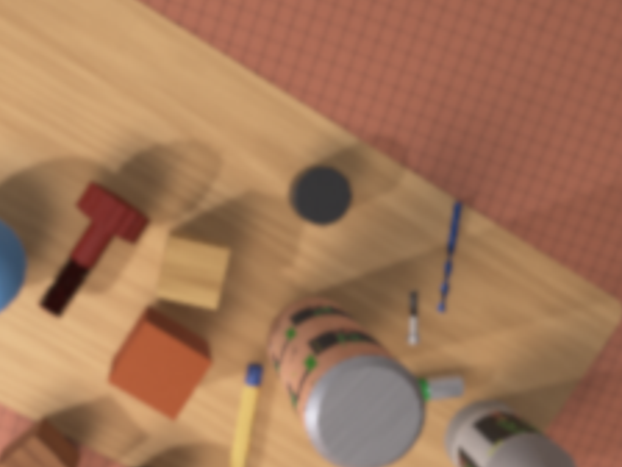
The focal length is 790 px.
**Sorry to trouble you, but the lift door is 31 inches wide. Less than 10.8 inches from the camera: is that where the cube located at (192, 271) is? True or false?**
false

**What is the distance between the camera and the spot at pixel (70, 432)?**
17.4 inches

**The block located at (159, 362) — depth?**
15.9 inches

